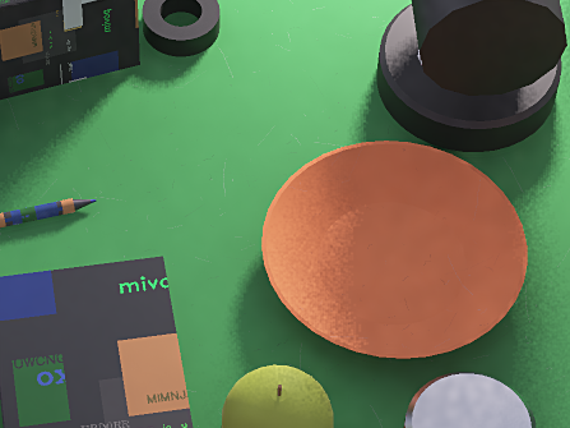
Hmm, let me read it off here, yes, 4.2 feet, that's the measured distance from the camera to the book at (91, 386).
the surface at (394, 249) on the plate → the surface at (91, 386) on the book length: 0.8 feet
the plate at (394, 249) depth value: 4.5 feet
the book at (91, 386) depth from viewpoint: 4.2 feet
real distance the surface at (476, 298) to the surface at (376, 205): 0.3 feet
